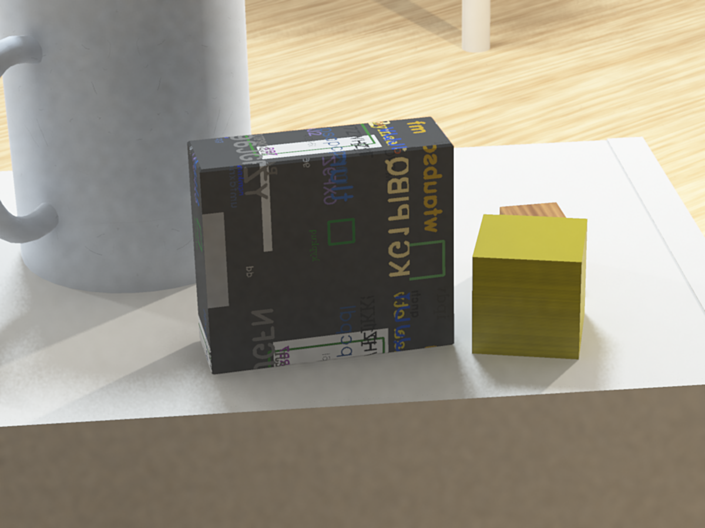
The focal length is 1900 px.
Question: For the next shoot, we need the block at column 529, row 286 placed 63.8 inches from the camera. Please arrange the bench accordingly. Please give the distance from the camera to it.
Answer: The depth of the block at column 529, row 286 is 25.2 inches.

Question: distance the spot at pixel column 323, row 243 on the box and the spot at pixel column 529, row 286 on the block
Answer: Taking depth into account, the spot at pixel column 323, row 243 on the box and the spot at pixel column 529, row 286 on the block are 2.8 inches apart.

